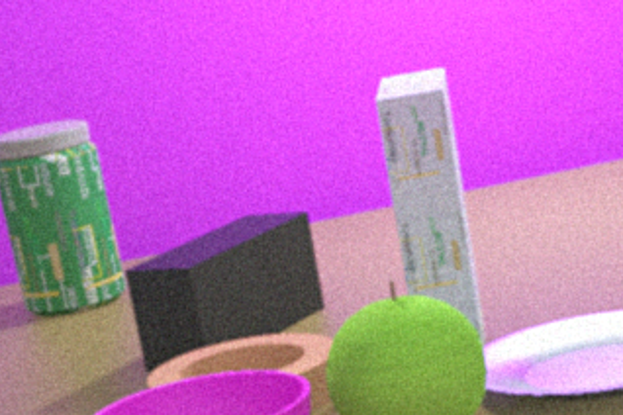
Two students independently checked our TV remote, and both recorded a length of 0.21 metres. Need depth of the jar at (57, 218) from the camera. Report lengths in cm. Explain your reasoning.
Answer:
Actual span ≈ 14.3 cm
Opposite edges: (37, 125), (78, 312)
Span in the image = √((78 - 37)² + (312 - 125)²) = 191 px
Focal length ≈ 1920 px
Depth = focal length × actual span / span in the image = 1920 × 14.3 / 191 = 143.7 cm
